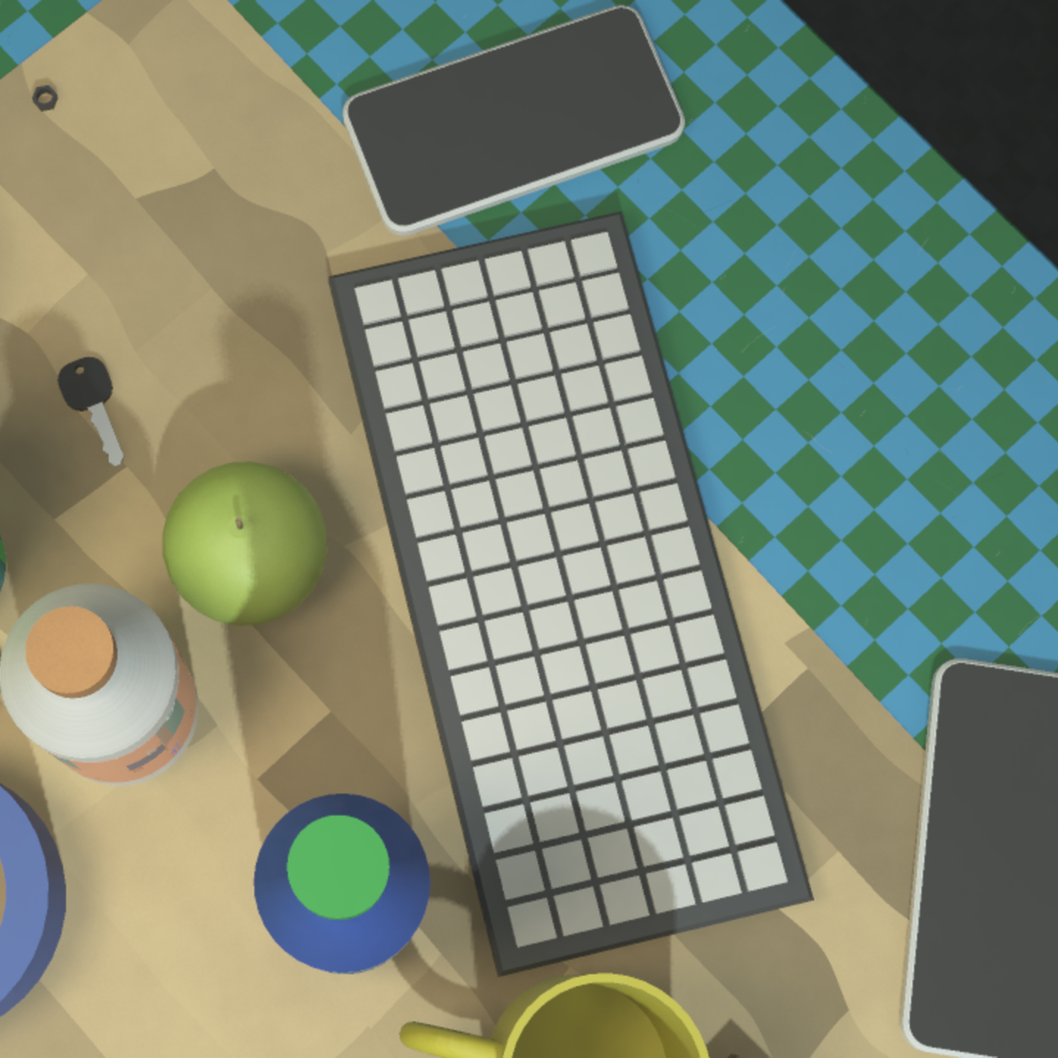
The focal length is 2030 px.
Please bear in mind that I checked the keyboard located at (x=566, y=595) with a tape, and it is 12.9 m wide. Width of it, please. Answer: About 12.9 cm, going by the photo. Is 12.9 m a typo?
